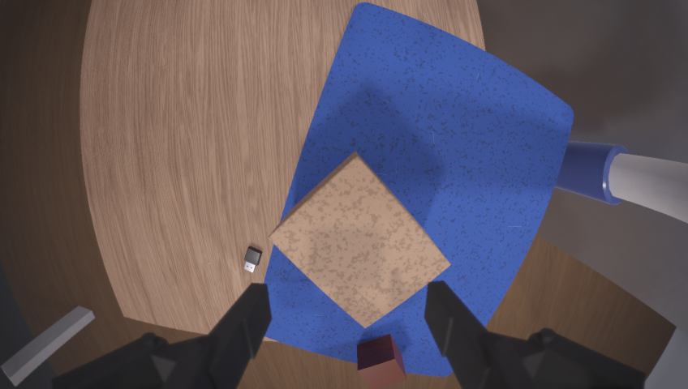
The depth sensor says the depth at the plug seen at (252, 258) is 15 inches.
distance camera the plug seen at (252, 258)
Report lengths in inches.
15 inches
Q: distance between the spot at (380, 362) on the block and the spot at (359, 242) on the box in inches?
~9.4 inches
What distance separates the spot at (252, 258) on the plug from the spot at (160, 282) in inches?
~8.9 inches
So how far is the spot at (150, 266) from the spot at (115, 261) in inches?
~4.4 inches
